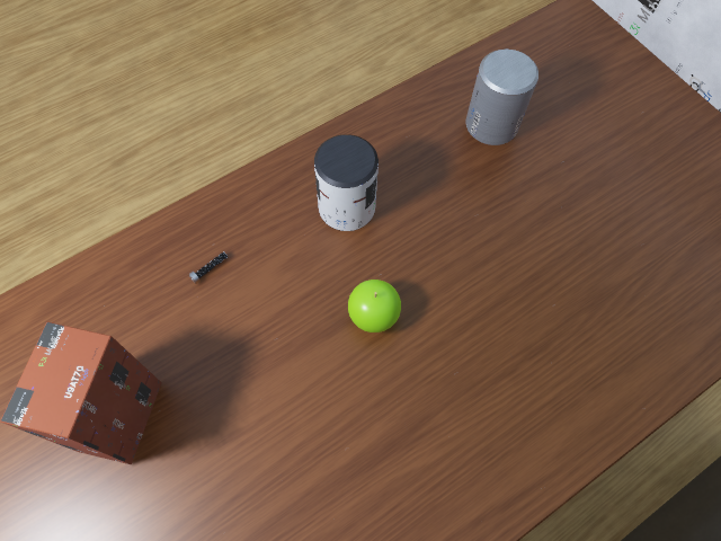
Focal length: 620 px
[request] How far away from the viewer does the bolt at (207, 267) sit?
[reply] Looks like 29.8 inches.
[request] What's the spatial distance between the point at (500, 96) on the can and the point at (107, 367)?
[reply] About 21.4 inches, straight-line.
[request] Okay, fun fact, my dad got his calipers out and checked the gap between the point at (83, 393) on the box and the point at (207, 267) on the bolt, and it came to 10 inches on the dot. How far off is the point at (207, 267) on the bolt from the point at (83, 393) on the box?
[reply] It comes to 10 inches.
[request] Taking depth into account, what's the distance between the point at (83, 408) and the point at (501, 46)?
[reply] 29.8 inches
